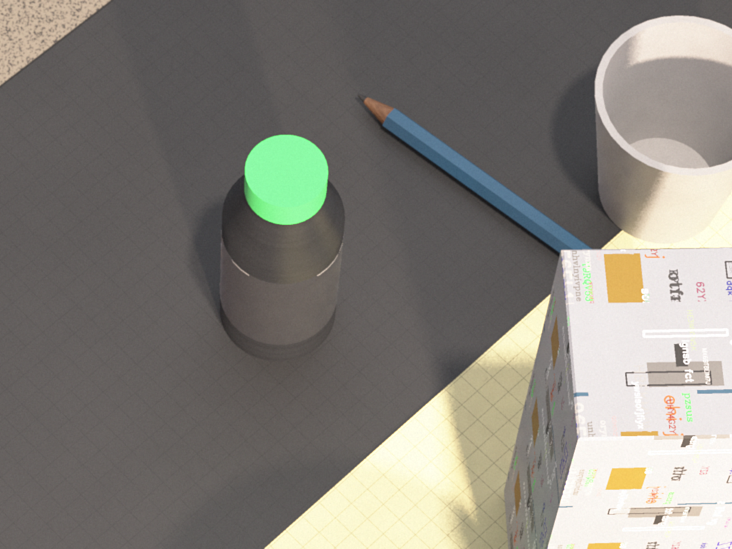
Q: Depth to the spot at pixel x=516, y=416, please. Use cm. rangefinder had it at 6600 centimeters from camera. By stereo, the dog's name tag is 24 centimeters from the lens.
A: It looks closer to 118.6 centimeters, so I'd double-check that 6600 centimeters.
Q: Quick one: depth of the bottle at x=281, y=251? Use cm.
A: 111.8 centimeters.
